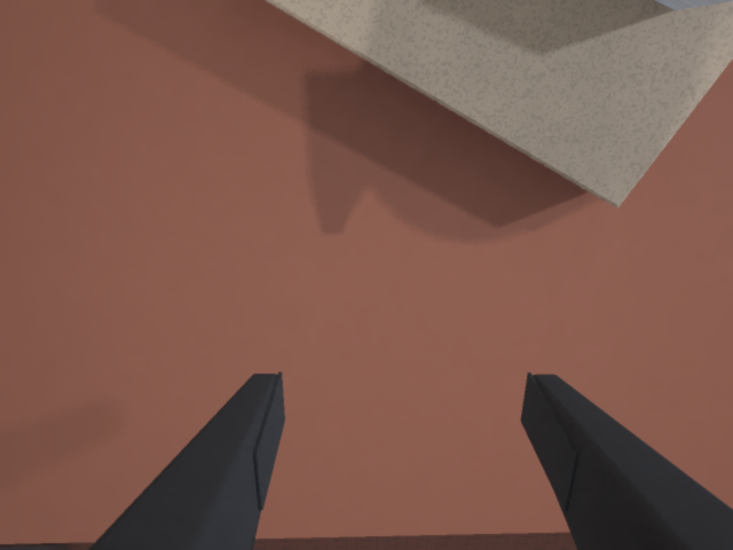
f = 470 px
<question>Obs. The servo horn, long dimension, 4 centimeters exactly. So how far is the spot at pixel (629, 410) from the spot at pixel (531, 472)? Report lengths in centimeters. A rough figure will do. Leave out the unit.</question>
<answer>6</answer>
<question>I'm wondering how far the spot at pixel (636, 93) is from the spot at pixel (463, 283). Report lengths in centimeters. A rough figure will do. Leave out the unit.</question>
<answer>9</answer>
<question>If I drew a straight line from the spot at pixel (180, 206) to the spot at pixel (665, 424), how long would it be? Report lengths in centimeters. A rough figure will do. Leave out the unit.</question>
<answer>24</answer>
